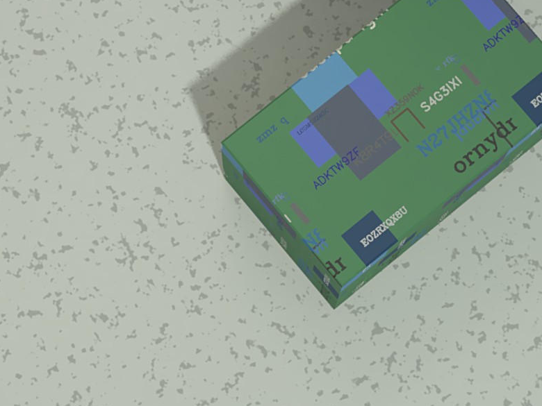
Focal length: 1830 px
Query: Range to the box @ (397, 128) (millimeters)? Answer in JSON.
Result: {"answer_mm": 681}
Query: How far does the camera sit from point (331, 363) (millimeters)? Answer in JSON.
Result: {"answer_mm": 738}
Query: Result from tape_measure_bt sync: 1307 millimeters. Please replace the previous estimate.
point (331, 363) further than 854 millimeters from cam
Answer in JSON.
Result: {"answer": true}
